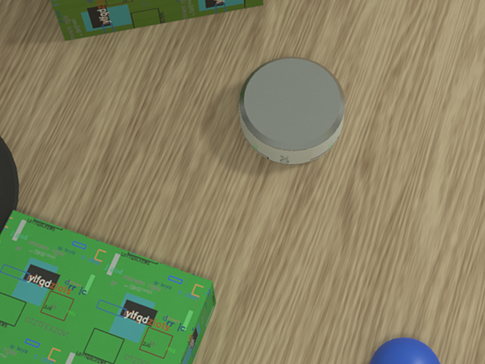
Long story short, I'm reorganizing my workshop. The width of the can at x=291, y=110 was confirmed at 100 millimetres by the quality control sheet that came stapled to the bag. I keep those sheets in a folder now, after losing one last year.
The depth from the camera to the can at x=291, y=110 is 878 millimetres.
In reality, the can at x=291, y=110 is 100 millimetres wide.
